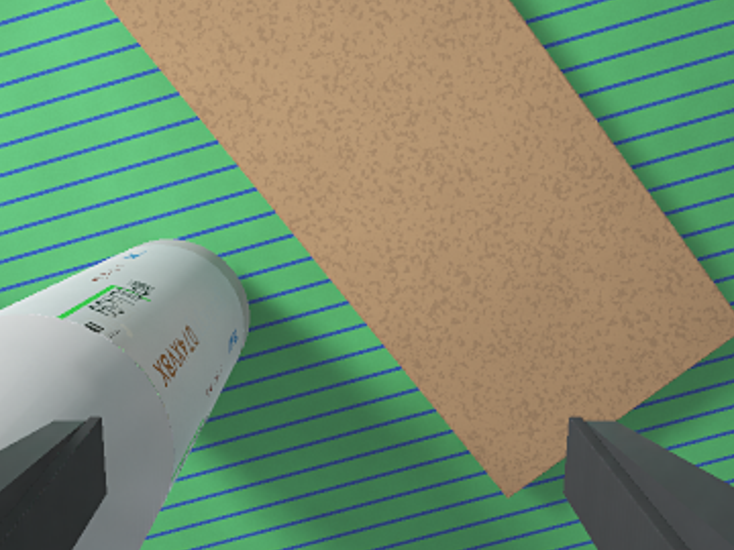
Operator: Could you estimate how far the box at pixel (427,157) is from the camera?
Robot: 220 millimeters
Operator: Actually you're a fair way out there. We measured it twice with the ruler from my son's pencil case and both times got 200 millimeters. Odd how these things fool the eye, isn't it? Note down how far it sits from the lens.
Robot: 200 millimeters
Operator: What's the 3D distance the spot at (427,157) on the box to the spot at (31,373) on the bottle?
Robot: 131 millimeters
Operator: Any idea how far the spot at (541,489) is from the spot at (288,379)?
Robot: 105 millimeters
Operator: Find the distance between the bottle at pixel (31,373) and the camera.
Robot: 106 millimeters
